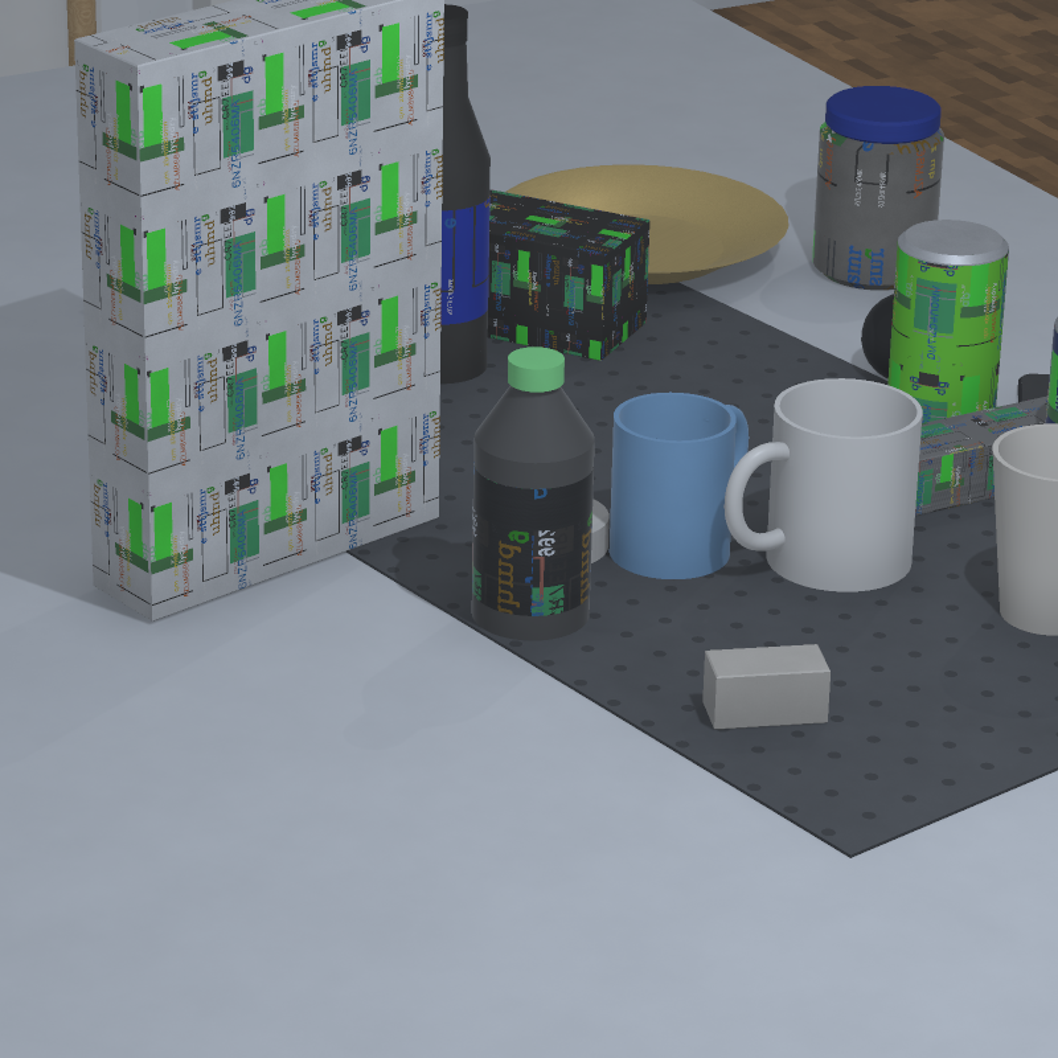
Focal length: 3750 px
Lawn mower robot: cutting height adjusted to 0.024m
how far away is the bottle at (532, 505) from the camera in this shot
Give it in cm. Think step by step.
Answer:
Physical size ≈ 15.9 cm
Opposite edges: (529, 639), (536, 347)
Size in pixels = √((536 - 529)² + (639 - 347)²) = 292 px
Depth = focal length × physical size / size in pixels = 3750 × 15.9 / 292 = 204.2 cm
